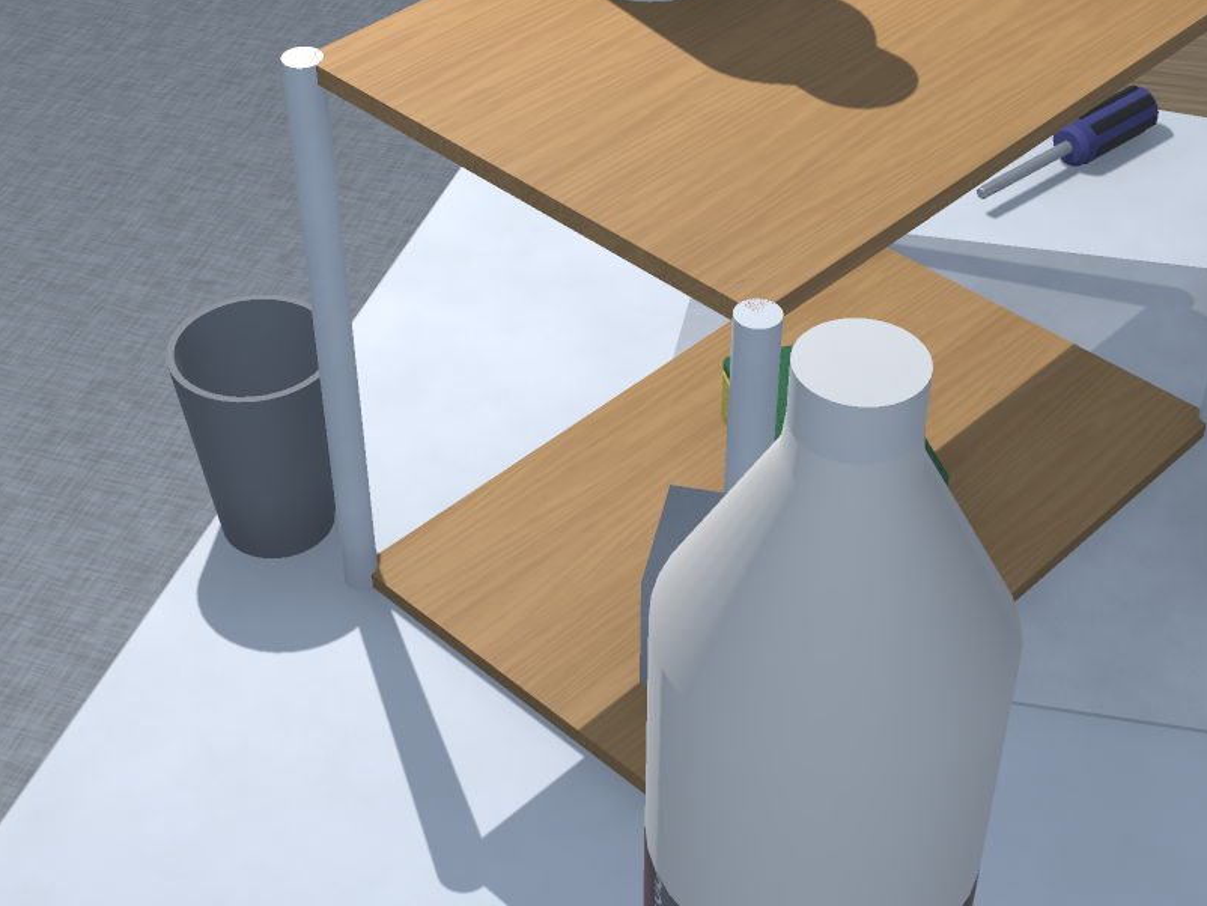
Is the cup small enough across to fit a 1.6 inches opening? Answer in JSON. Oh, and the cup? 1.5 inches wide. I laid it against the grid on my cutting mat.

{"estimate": true}

